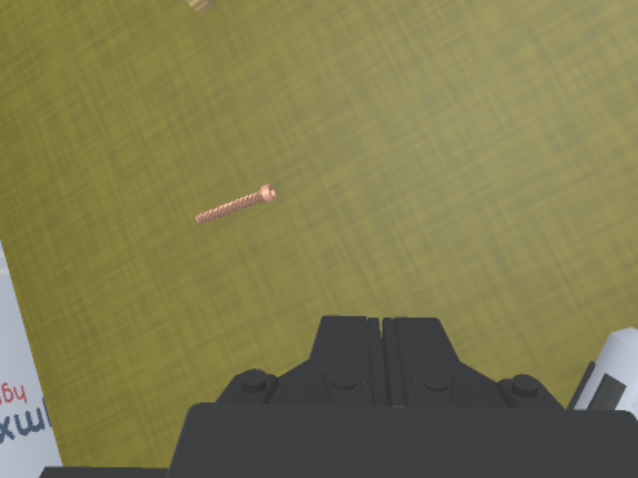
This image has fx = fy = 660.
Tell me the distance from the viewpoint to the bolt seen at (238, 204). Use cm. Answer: about 16.8 centimetres
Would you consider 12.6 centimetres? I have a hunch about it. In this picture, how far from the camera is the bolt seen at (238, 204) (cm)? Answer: about 16.8 centimetres
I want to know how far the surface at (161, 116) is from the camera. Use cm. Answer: about 18.1 centimetres
